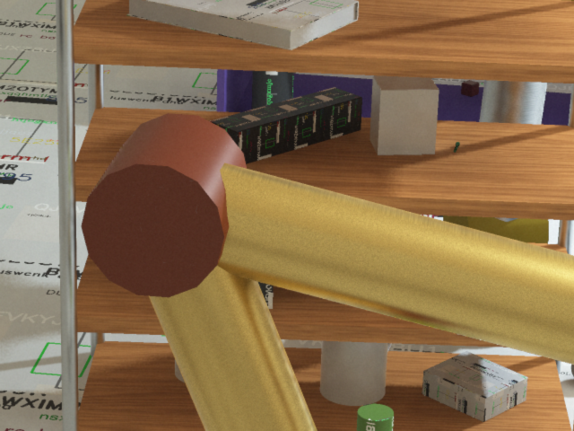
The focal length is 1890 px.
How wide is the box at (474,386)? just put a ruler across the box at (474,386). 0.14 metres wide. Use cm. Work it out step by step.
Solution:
Actual span = 14.0 cm (given)
No estimate is needed, so the answer is 14.0 cm.
